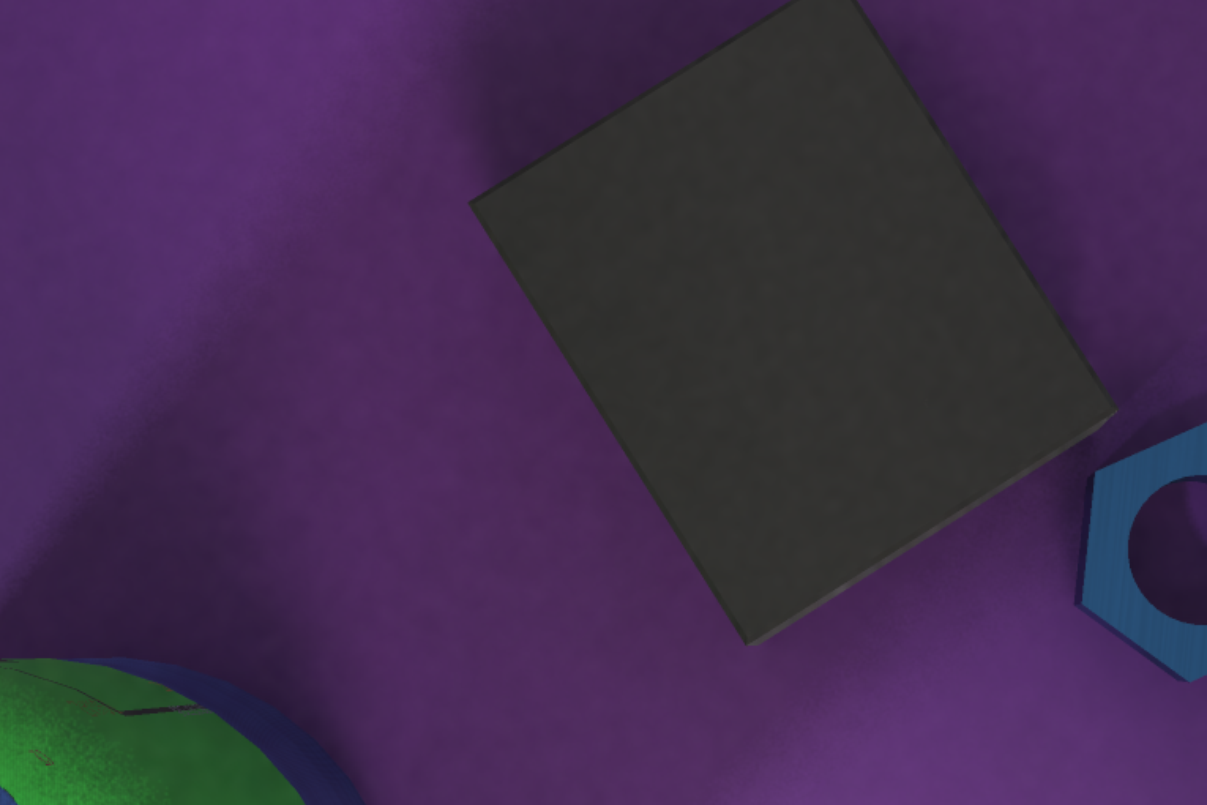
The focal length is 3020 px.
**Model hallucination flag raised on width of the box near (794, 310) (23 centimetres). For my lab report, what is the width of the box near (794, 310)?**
5.8 centimetres

